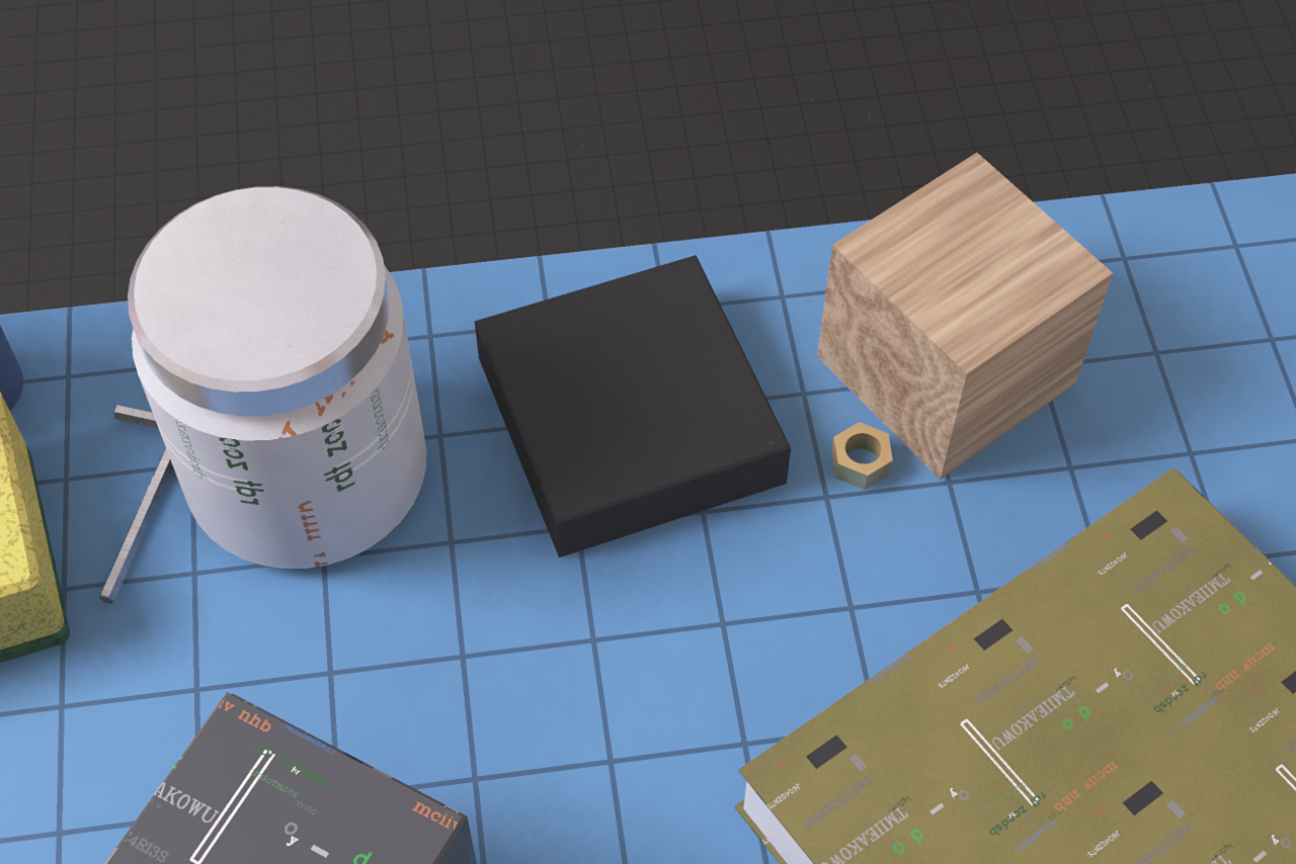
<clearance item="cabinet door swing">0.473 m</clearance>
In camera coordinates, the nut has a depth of 0.58 m.
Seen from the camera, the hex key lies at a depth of 0.566 m.
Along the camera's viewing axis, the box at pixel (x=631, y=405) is 0.566 m out.
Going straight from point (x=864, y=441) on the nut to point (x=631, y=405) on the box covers 0.071 m.
